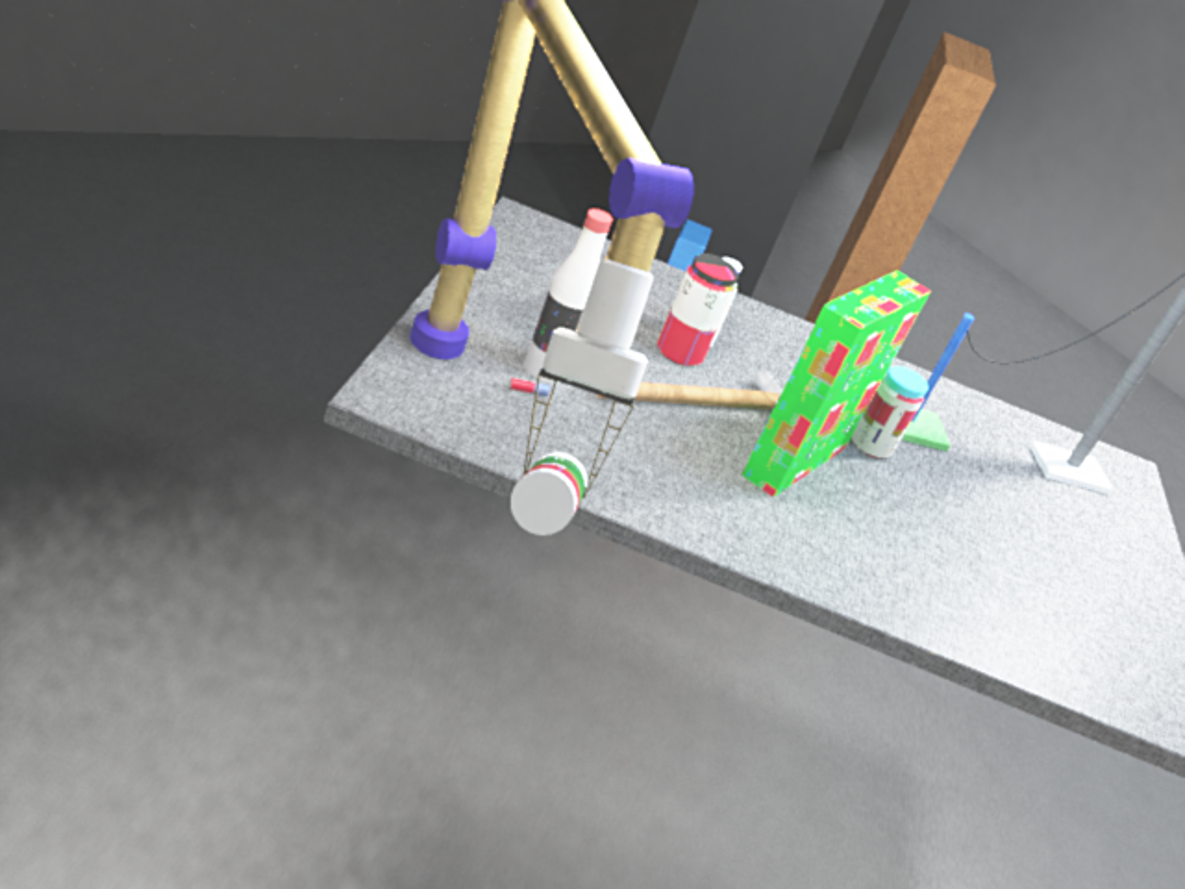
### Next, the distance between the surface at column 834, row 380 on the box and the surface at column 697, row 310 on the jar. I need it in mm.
Roughly 302 mm.

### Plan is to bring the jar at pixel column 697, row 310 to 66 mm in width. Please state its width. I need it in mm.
Roughly 69 mm.

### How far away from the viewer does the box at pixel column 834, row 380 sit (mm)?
Roughly 1482 mm.

